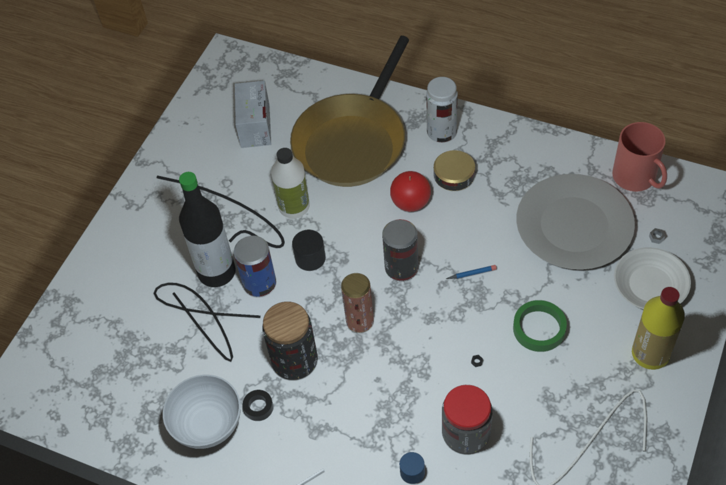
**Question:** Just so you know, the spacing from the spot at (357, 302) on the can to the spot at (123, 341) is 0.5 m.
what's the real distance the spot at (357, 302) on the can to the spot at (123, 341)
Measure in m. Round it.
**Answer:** 0.5

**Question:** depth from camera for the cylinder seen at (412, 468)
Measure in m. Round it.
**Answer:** 2

